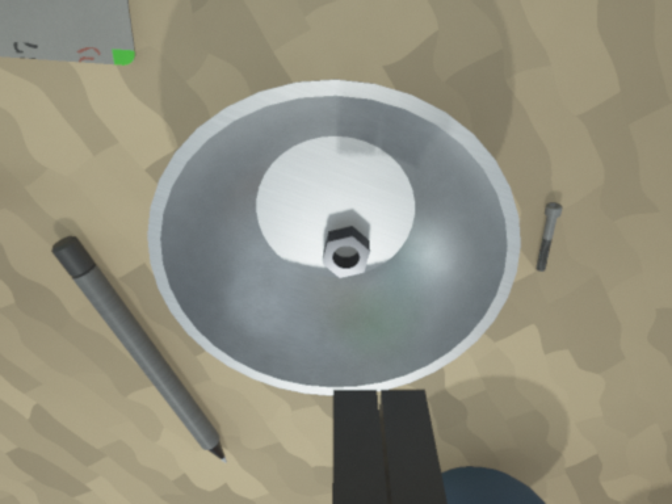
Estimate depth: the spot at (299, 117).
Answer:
13cm.
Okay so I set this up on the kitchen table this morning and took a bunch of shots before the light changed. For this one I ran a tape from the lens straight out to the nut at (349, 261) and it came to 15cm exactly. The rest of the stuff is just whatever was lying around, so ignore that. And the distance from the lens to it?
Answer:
15cm.
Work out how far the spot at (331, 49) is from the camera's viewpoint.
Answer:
13cm.
